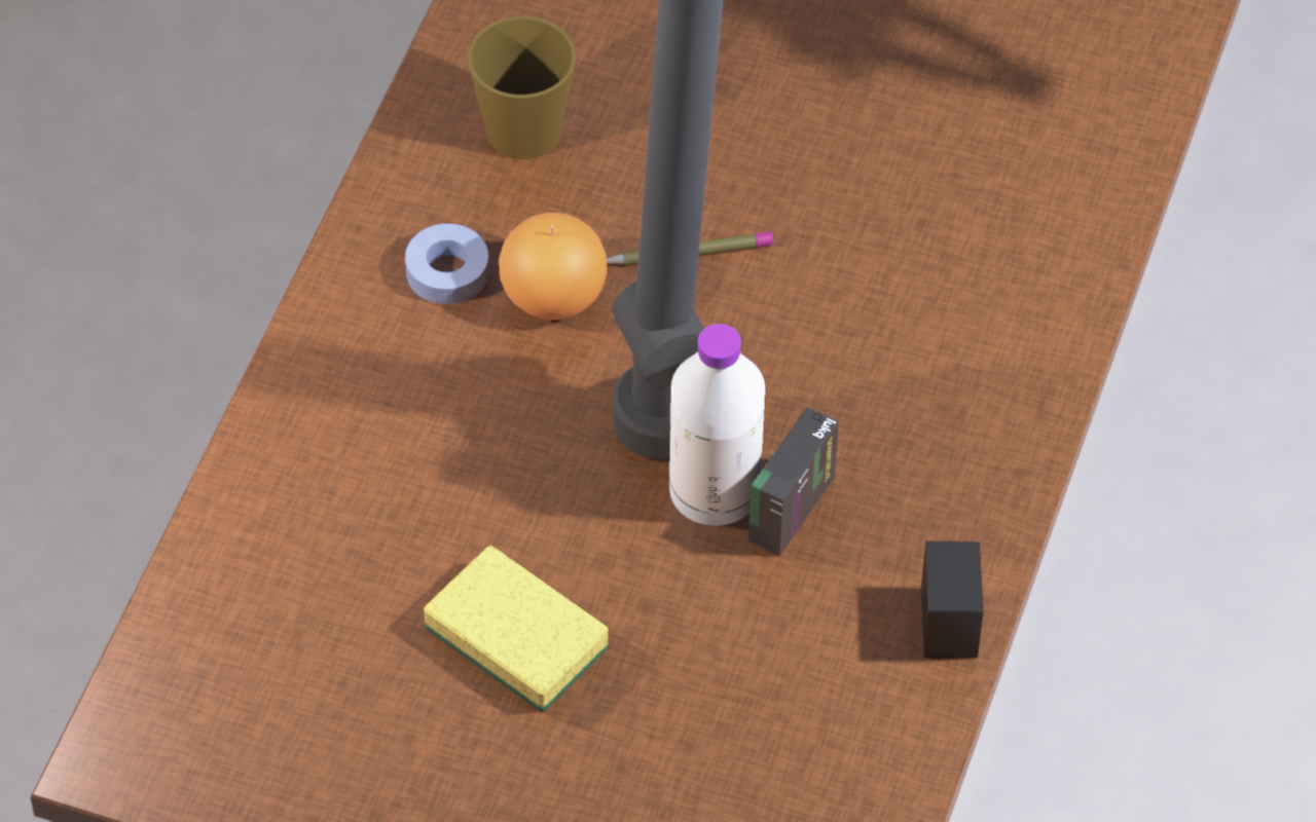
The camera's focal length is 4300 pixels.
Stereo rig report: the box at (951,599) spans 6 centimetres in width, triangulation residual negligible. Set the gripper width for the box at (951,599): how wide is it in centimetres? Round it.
6 centimetres.

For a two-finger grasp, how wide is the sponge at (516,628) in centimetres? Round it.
11 centimetres.

